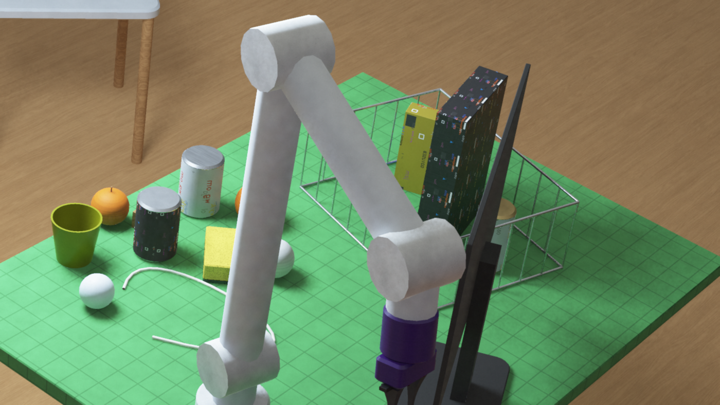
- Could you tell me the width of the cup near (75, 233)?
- approx. 0.07m
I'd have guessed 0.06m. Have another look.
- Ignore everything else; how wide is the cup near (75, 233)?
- approx. 0.07m
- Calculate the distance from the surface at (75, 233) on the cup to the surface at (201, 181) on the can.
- approx. 0.27m
